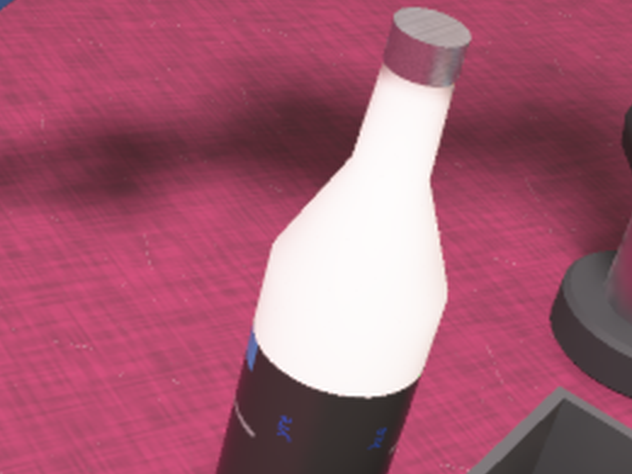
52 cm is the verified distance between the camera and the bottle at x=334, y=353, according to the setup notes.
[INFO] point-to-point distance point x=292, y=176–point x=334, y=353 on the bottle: 39 cm
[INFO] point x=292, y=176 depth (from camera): 90 cm
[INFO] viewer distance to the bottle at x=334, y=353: 52 cm
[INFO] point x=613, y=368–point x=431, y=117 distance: 33 cm
